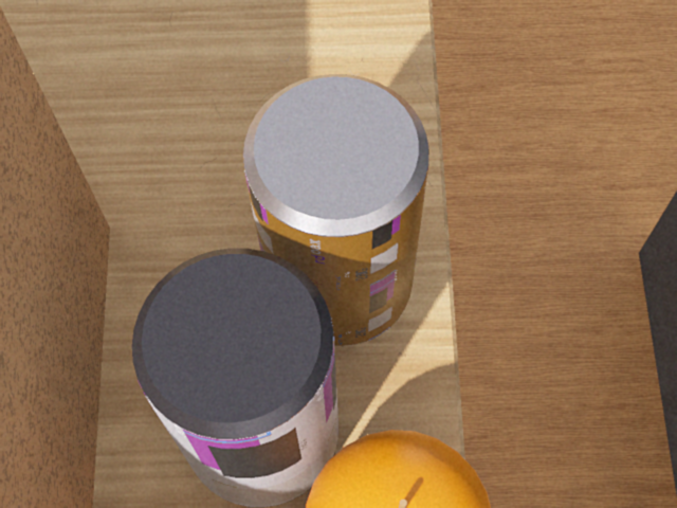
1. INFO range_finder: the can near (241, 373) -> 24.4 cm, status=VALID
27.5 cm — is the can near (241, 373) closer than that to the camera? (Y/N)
Y
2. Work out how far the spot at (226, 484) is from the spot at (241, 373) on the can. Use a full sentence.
The Euclidean distance from the spot at (241, 373) on the can to the spot at (226, 484) measures 6 cm.
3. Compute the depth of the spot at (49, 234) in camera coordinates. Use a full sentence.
The distance between the lens and the spot at (49, 234) is 28.5 cm.
